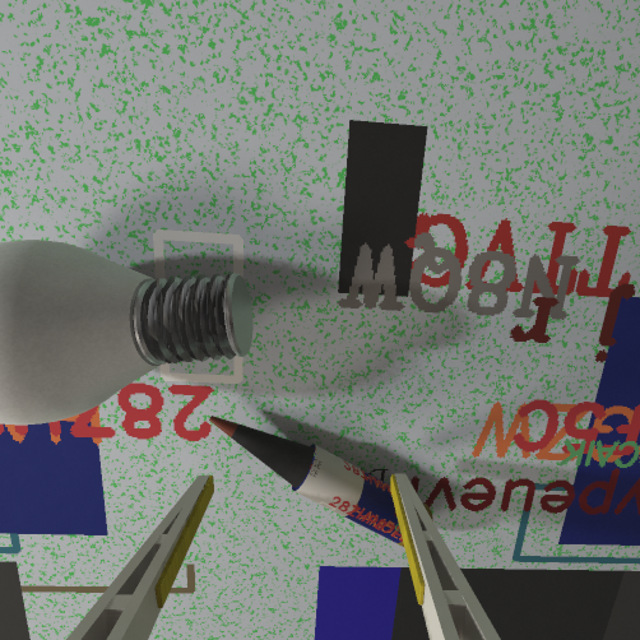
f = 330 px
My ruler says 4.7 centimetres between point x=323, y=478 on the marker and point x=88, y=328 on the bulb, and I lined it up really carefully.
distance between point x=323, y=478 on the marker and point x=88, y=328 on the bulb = 4.7 centimetres.
